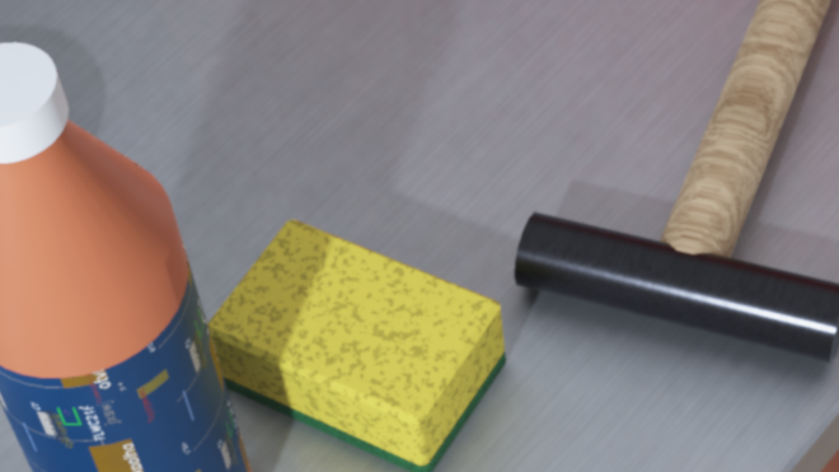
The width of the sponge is 6.3 cm.
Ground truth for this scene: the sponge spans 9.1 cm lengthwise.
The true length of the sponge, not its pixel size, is 9.1 cm.
